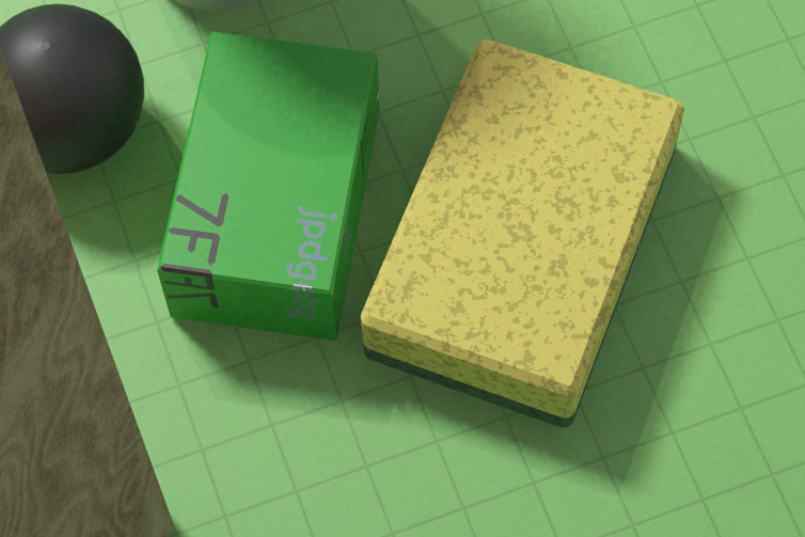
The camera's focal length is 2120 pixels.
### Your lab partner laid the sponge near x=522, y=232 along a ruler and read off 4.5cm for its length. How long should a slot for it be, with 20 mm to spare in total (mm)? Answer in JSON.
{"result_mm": 65}

